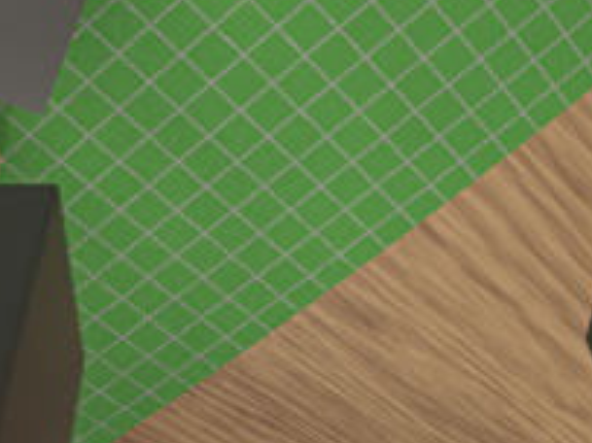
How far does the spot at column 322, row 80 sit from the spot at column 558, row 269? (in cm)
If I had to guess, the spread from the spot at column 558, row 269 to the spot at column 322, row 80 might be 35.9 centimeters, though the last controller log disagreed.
10.1 centimeters
